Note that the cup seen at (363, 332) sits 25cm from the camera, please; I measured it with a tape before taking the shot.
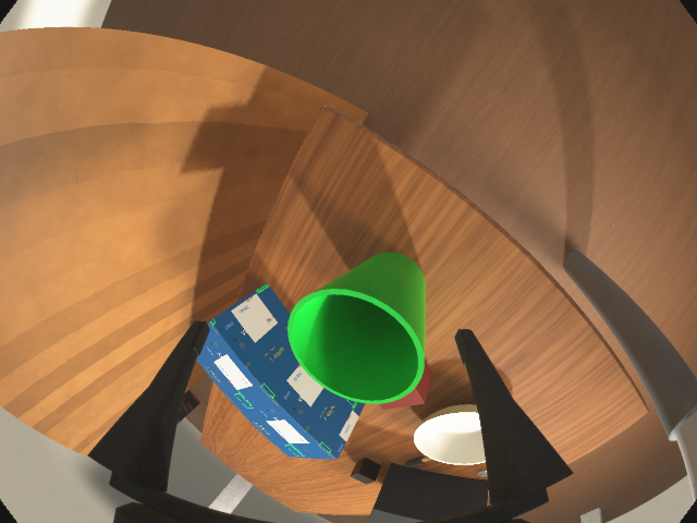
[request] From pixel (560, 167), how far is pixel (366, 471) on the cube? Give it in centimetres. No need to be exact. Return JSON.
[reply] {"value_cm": 116}
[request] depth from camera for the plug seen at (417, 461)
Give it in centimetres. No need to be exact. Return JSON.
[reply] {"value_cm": 35}
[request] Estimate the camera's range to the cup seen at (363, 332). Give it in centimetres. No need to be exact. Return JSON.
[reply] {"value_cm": 25}
